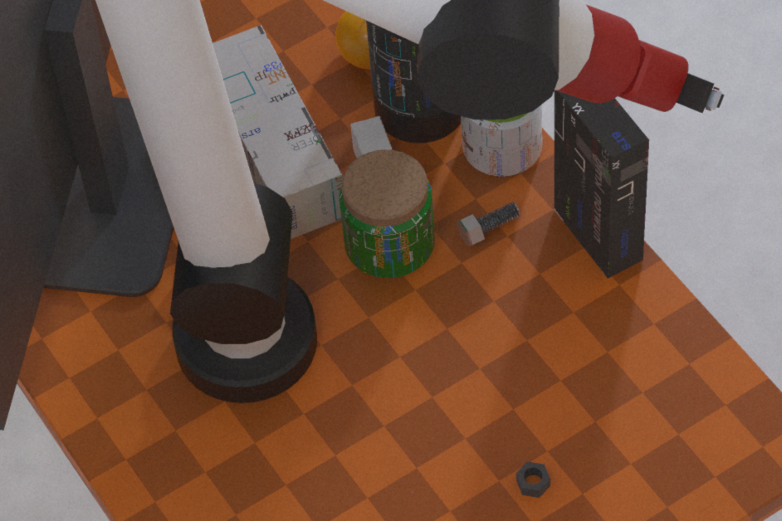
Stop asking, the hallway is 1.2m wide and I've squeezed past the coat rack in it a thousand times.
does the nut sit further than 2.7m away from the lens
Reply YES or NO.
NO
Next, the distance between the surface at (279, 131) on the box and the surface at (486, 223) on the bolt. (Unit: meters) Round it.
0.2m
